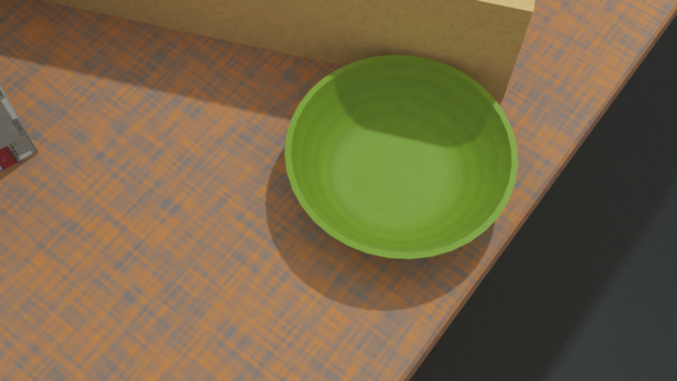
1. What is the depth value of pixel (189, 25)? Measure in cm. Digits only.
47
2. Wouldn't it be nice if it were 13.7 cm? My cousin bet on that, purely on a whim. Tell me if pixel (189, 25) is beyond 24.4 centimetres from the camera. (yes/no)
Yes
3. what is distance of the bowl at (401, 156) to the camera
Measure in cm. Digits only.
43.7
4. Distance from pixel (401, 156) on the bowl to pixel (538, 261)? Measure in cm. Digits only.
84.8
